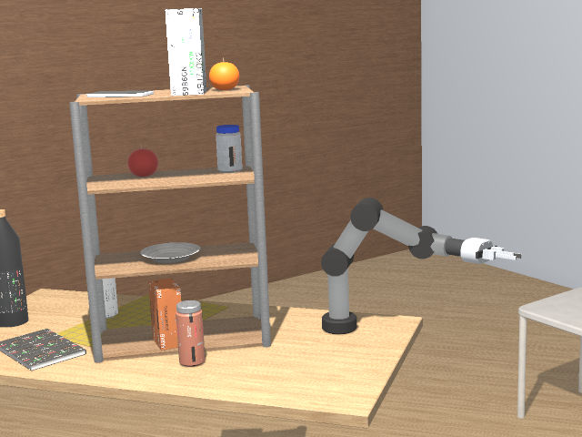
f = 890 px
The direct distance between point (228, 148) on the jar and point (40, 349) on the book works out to 0.67 meters.
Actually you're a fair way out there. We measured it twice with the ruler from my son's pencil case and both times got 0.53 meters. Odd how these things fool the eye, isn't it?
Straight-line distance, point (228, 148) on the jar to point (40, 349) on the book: 0.53 meters.
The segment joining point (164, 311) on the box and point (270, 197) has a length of 2.54 meters.
